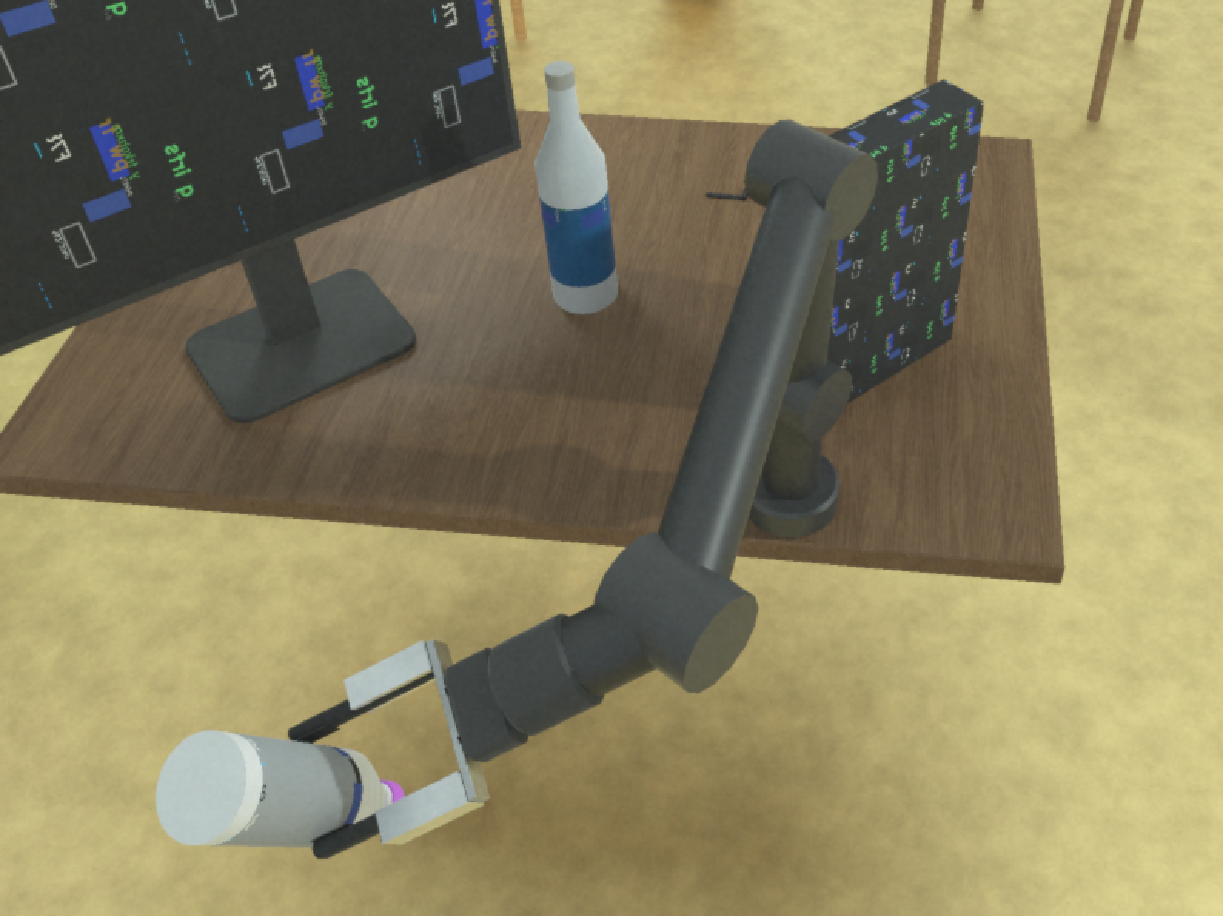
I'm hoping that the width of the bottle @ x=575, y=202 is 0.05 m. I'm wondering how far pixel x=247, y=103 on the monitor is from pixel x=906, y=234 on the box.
~0.66 m
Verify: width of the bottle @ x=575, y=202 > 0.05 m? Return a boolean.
true
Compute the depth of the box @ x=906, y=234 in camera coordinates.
1.31 m, roughly.
